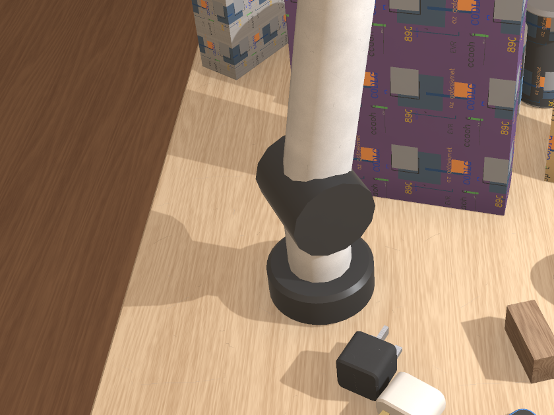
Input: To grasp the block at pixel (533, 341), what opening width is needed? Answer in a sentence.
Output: I'd say 33 millimetres.
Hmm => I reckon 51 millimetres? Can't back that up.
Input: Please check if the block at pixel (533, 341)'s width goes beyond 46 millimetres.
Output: No
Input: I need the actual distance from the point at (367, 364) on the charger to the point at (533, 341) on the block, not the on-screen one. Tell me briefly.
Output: 133 millimetres
